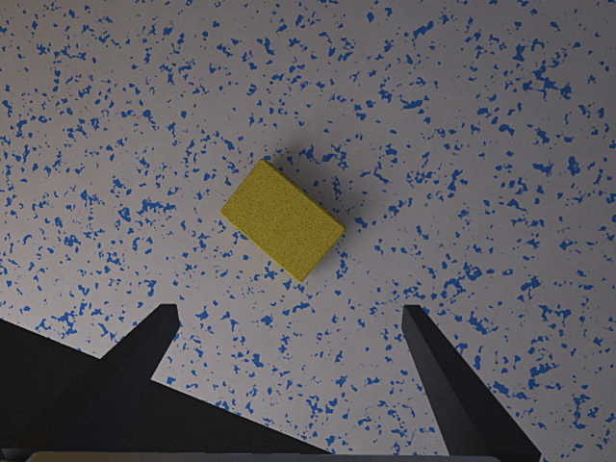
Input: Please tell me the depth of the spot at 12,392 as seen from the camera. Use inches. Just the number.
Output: 56.7
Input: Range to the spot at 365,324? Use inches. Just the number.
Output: 13
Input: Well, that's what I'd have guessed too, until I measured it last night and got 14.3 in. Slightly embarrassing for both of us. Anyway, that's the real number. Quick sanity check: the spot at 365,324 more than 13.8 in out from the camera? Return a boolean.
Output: True
